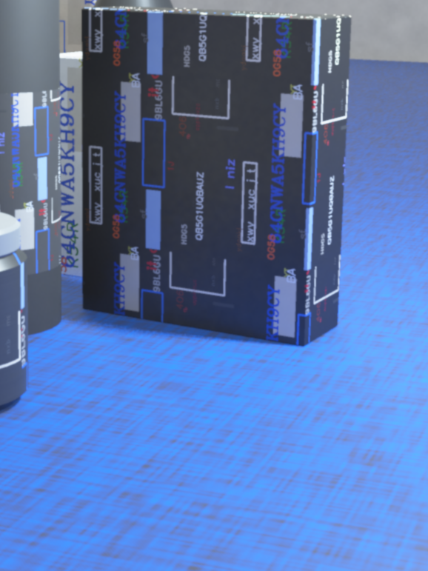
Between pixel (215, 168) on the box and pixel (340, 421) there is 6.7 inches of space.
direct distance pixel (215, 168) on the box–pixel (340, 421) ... 6.7 inches.
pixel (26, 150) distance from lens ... 25.4 inches.
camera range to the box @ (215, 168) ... 26.1 inches.
